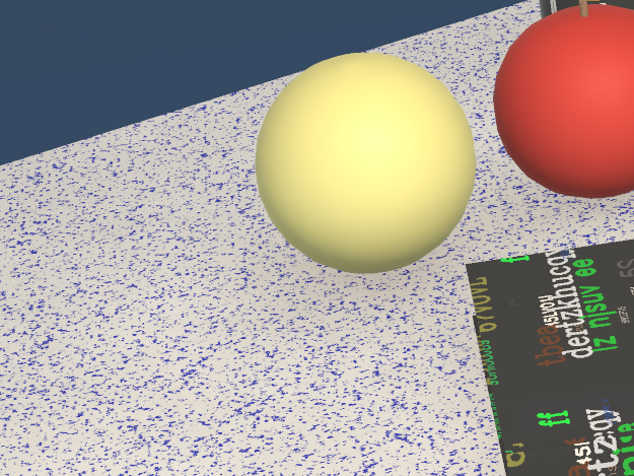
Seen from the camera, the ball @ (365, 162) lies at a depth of 118 centimeters.
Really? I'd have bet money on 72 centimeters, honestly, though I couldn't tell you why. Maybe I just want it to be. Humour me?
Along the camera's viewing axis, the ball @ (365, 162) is 118 centimeters out.
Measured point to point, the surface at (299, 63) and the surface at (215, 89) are 9 centimeters apart.
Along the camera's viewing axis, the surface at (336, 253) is 120 centimeters out.
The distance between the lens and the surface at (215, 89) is 381 centimeters.
